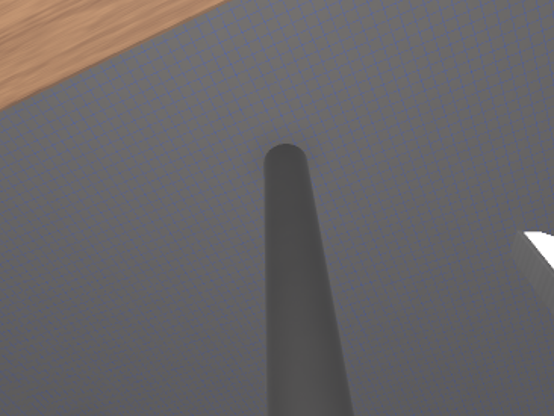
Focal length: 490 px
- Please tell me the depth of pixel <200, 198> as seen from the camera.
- Approx. 1037 millimetres
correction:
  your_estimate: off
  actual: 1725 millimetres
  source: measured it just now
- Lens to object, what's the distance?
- 1725 millimetres
